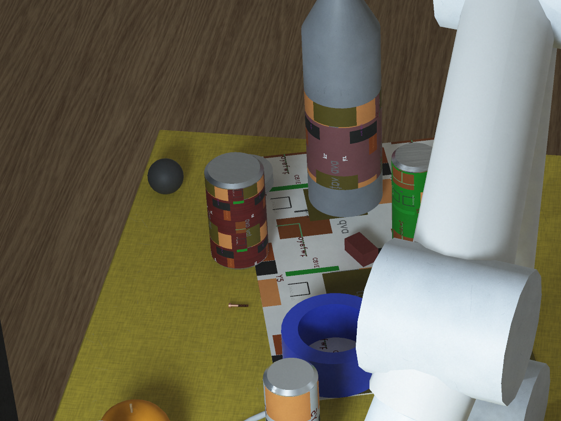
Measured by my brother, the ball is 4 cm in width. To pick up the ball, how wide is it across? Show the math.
Physical size = 4.0 cm (given)
There's nothing to calculate: the width is 4.0 cm.
